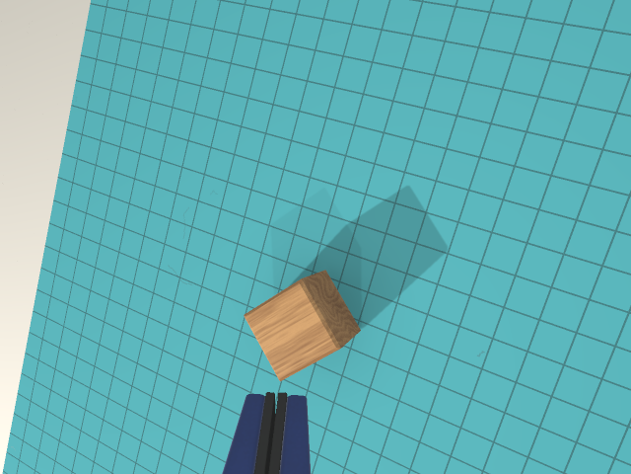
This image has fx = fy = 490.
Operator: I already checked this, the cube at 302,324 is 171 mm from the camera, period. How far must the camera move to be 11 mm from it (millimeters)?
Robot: 160
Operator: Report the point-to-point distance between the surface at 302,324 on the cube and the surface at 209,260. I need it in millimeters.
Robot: 65
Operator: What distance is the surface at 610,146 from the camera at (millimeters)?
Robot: 158
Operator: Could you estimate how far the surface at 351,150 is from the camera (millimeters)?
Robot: 189
